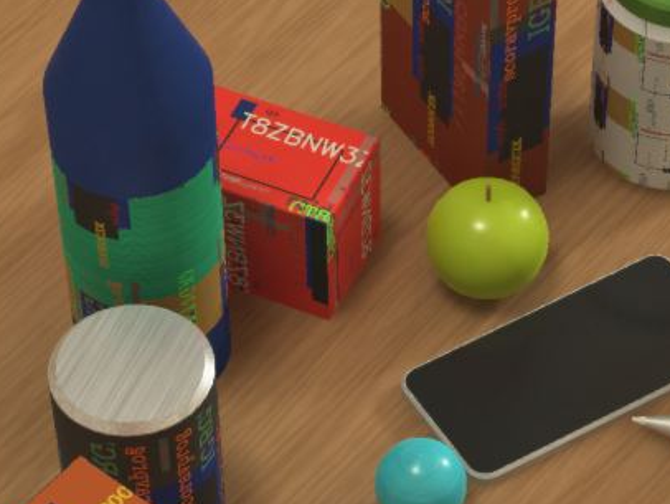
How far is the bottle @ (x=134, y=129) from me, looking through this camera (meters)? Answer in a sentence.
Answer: That's 1.27 metres.
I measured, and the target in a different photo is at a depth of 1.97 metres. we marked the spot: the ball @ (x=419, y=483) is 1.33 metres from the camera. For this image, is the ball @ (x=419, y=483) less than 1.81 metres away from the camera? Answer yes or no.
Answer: yes
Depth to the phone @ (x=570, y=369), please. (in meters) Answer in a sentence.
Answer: The depth is 1.41 metres.
